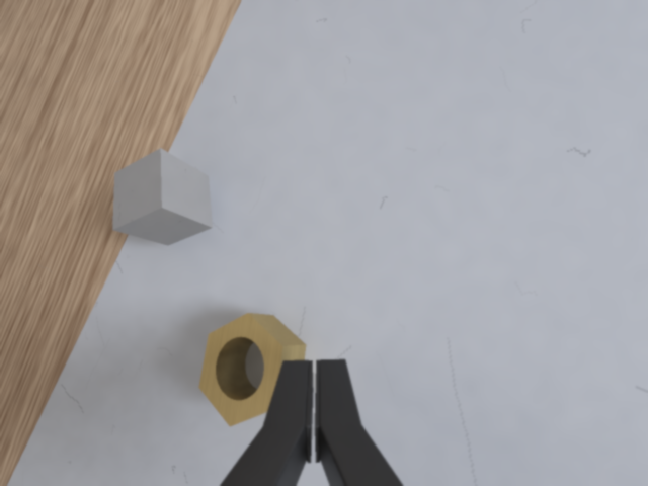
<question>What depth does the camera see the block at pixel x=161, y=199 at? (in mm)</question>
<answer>158</answer>
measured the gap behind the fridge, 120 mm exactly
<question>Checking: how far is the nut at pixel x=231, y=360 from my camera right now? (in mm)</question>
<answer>148</answer>
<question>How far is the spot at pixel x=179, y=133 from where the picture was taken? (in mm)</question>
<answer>220</answer>
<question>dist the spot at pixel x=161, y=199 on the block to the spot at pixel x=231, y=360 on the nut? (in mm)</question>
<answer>83</answer>
